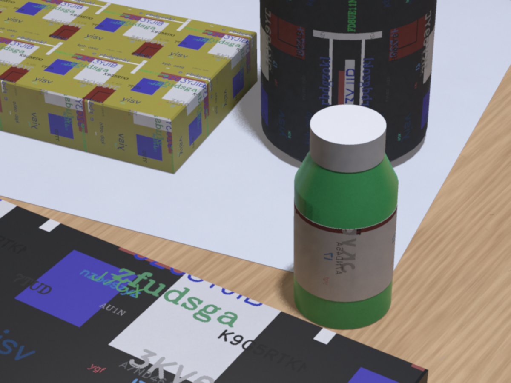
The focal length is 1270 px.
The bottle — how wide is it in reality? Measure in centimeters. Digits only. 4.2
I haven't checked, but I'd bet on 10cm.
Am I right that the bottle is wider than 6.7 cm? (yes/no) no
